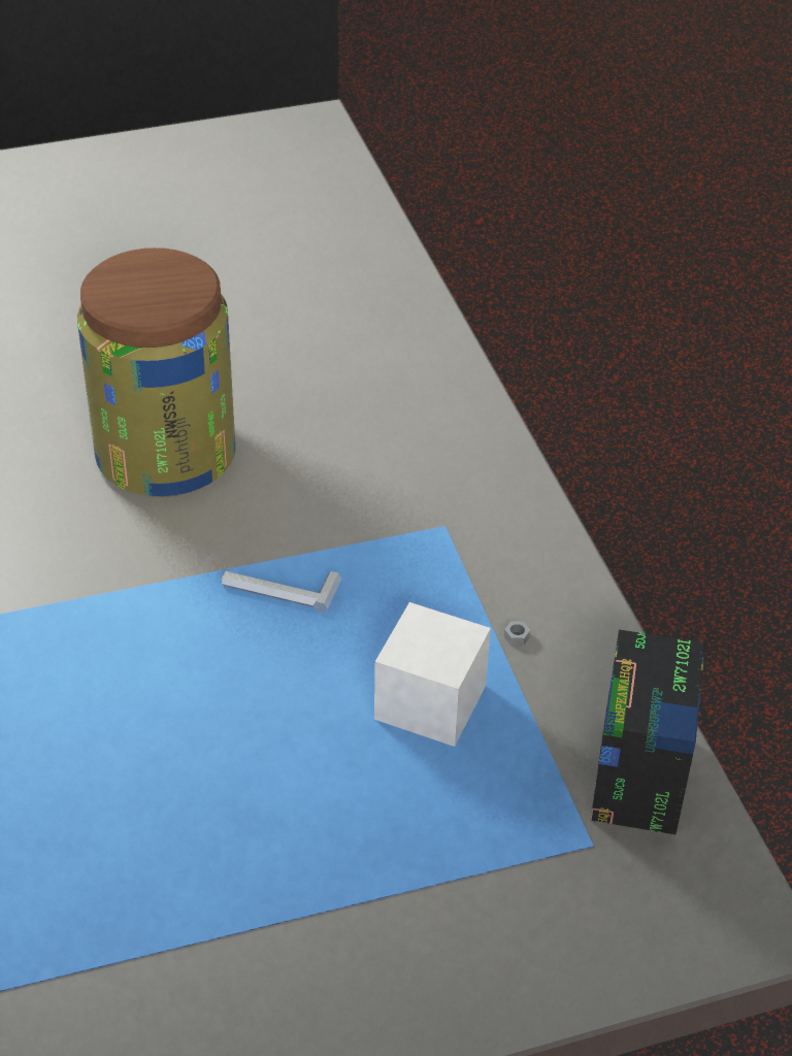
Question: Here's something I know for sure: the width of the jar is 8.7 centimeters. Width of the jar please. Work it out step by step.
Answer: Physical size ≈ 8.7 cm (as stated)
Answer: 8.7 cm
